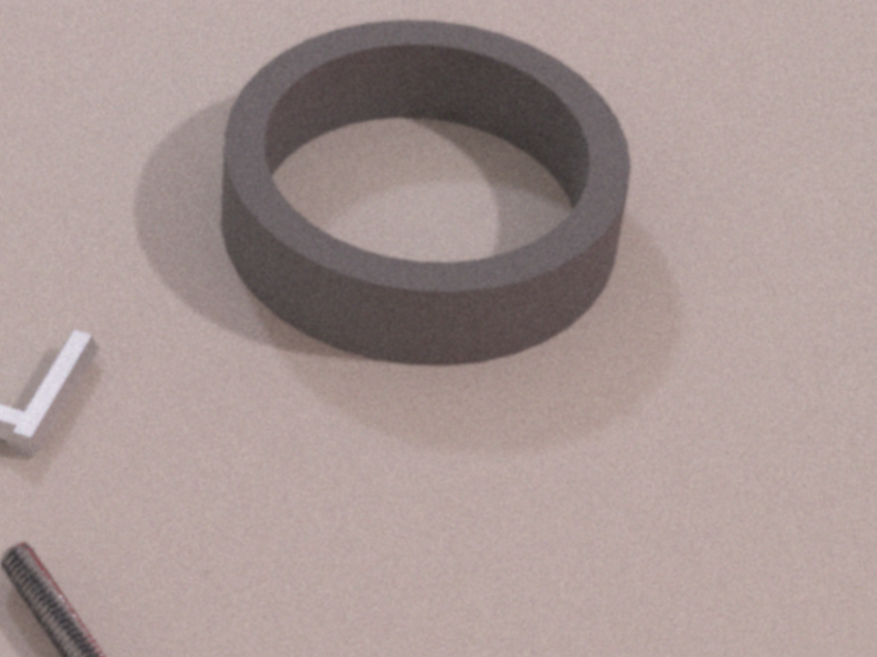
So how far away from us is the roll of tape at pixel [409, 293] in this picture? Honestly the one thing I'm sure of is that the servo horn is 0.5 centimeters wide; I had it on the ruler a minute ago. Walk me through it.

Actual span ≈ 9.2 cm
Edge pixels: (224, 166), (621, 219)
Span in the image = √((621 - 224)² + (219 - 166)²) = 401 px
Focal length ≈ 2860 px
Distance from the camera = focal length · actual span / span in the image = 2860 · 9.2 / 401 = 65.6 cm
